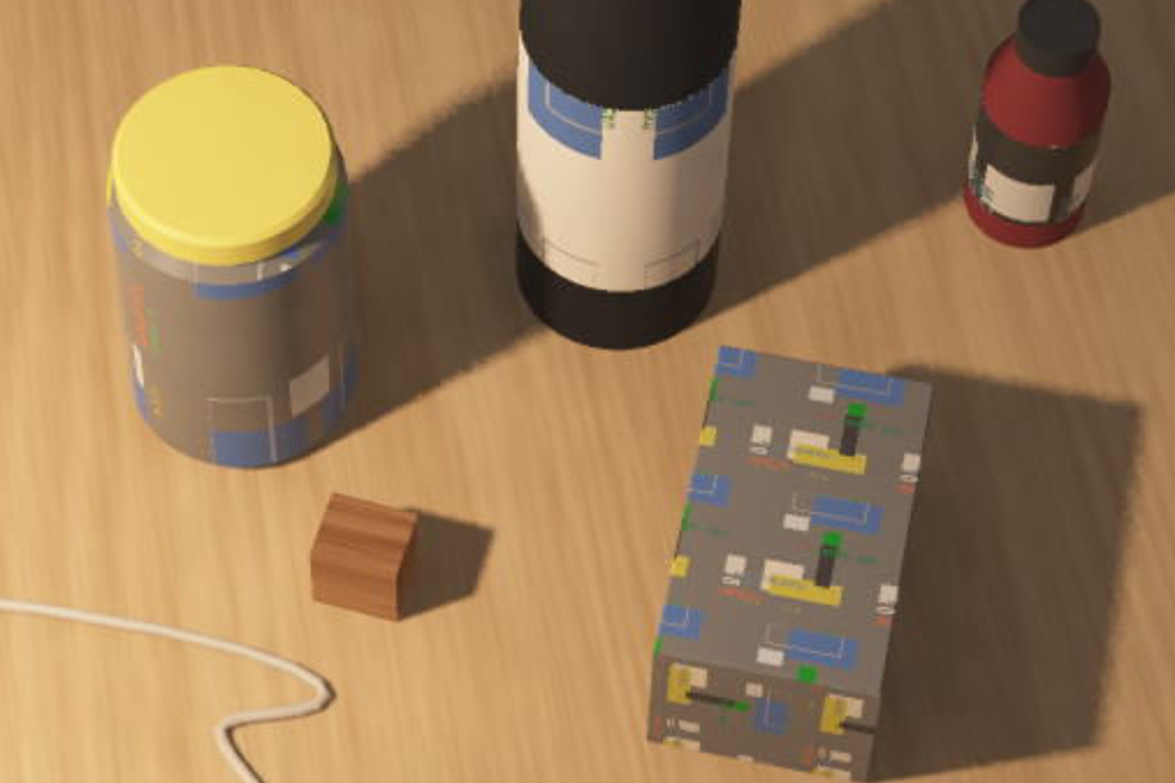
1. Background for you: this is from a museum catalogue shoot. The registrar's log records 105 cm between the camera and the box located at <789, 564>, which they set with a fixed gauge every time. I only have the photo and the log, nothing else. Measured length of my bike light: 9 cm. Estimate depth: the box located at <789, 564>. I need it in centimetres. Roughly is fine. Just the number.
105
